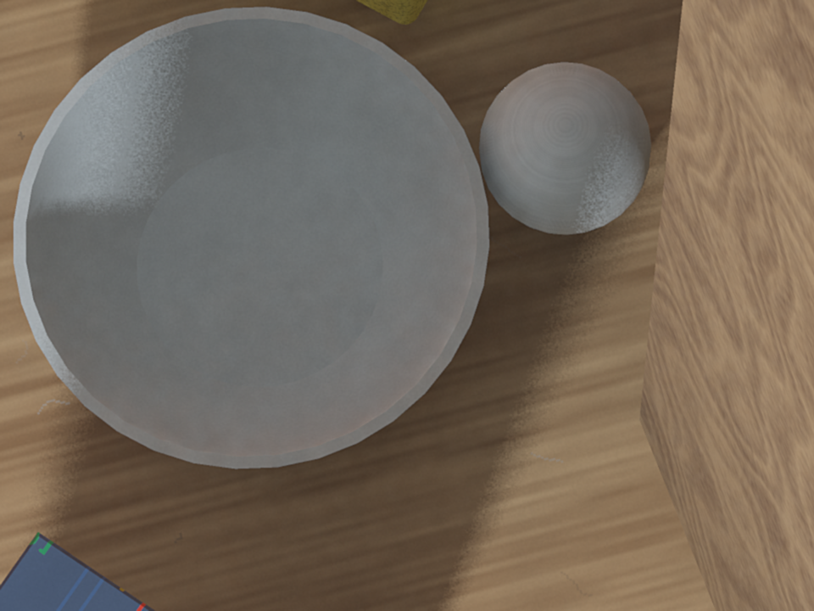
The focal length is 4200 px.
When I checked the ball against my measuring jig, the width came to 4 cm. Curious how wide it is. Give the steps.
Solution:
Physical span ≈ 4.0 cm (given)
So the width is 4.0 cm.
